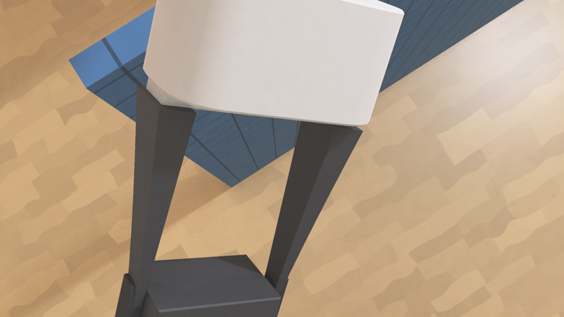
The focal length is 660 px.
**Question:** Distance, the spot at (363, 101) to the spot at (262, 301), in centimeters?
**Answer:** Roughly 10.6 centimetres.

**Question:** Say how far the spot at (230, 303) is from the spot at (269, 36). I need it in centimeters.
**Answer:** Roughly 12.7 centimetres.

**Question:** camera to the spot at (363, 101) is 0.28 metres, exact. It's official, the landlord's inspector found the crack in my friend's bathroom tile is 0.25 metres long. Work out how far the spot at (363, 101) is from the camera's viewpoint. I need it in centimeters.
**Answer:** 28 centimetres.

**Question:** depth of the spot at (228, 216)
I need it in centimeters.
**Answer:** Roughly 143.6 centimetres.

